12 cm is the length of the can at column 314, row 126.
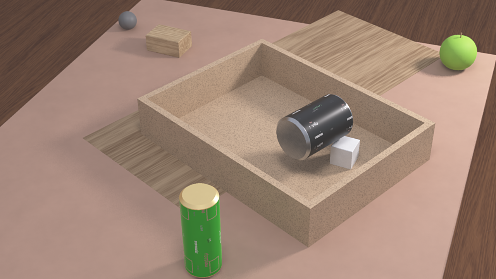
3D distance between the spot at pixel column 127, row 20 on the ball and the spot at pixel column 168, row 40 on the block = 13.5 cm.
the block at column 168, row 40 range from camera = 148 cm.
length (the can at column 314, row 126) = 12 cm.
